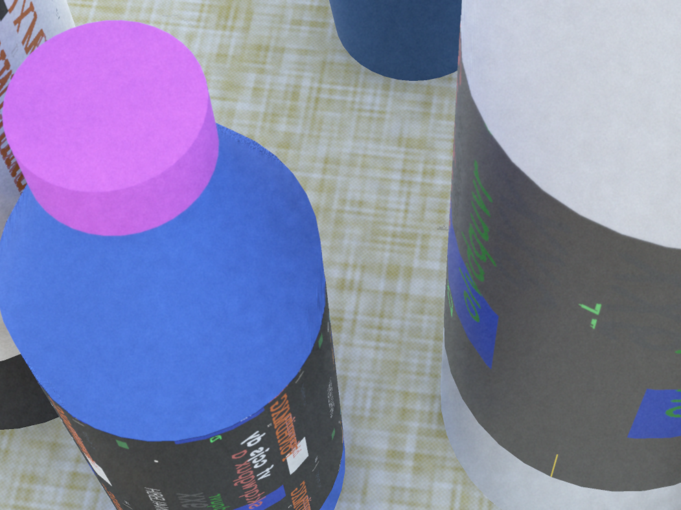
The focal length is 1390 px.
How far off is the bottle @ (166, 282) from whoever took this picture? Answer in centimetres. About 21.9 centimeters
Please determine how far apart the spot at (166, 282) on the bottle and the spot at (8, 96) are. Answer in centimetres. About 3.8 centimeters
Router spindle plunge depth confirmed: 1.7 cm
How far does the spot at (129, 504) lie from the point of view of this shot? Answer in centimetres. About 29.4 centimeters
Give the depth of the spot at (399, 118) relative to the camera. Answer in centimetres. About 39 centimeters
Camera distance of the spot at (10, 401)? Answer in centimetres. About 33.7 centimeters
